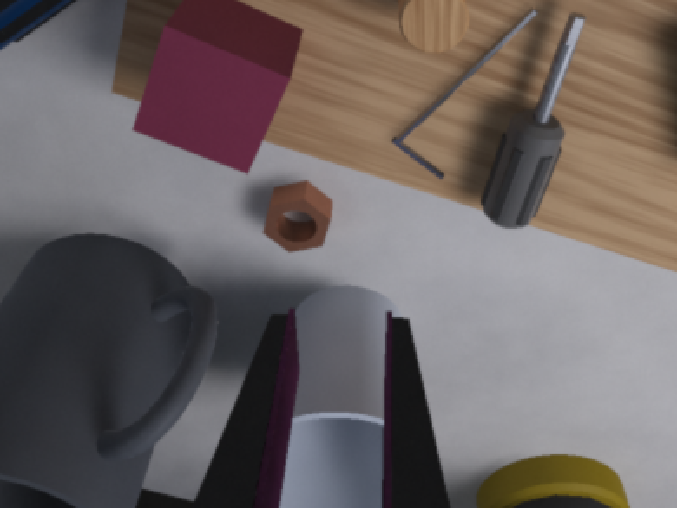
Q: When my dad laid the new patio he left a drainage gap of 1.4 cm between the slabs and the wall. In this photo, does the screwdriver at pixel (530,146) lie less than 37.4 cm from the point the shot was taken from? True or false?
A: true
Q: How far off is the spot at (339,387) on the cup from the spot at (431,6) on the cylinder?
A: 14.4 cm
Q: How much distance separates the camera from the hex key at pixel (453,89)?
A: 23.9 cm
